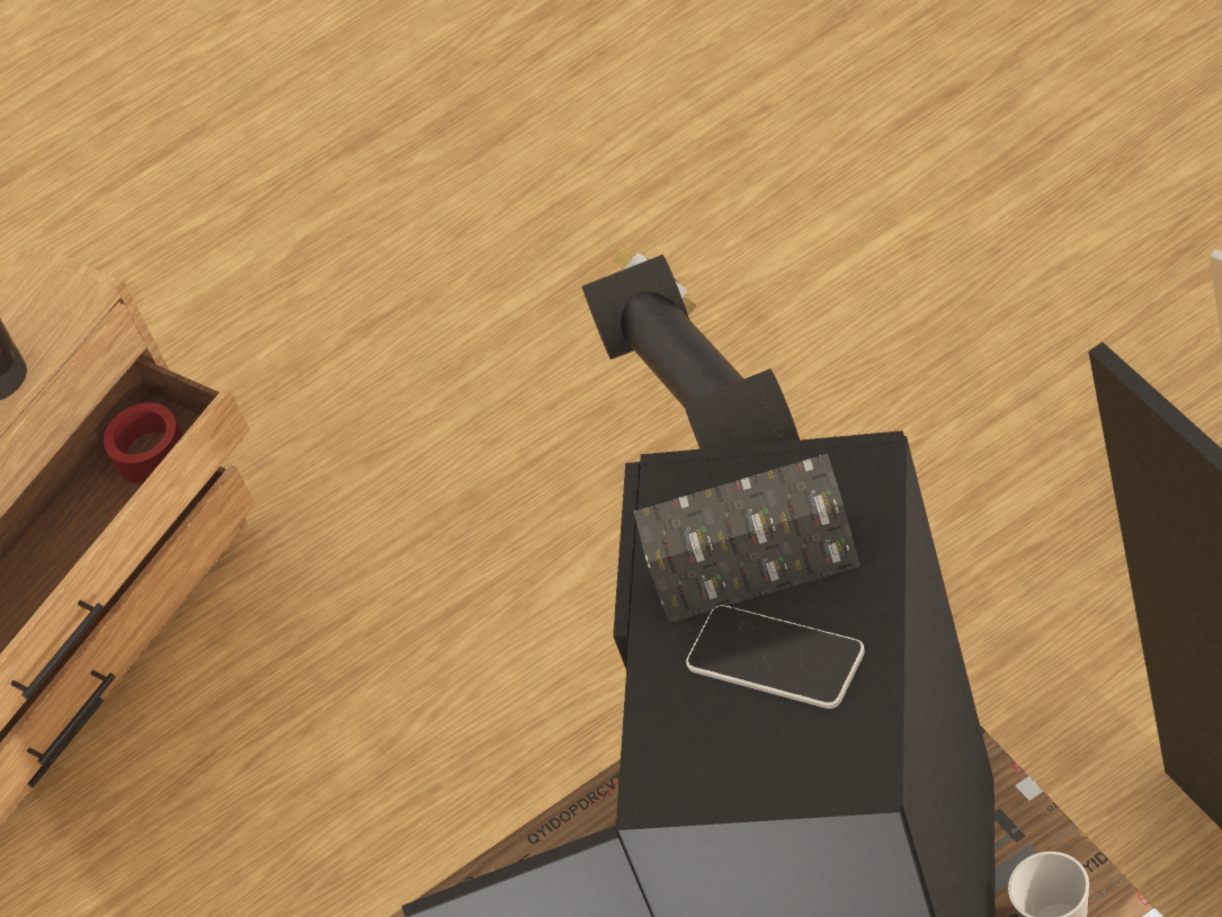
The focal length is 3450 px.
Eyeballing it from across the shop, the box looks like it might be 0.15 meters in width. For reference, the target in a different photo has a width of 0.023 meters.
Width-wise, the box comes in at 0.11 meters.
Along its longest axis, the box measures 0.18 meters.
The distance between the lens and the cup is 3.54 meters.
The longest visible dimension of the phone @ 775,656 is 0.15 meters.
